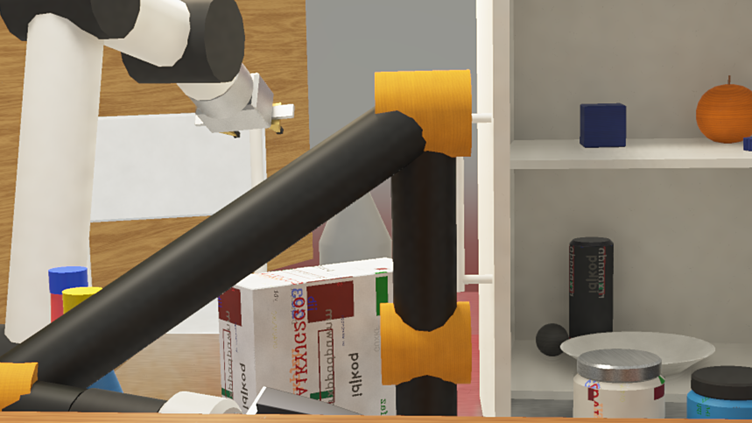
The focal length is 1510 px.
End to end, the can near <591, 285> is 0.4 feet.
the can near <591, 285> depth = 6.2 feet
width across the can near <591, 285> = 0.2 feet
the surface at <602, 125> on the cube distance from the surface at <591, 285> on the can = 0.7 feet
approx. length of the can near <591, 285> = 0.4 feet
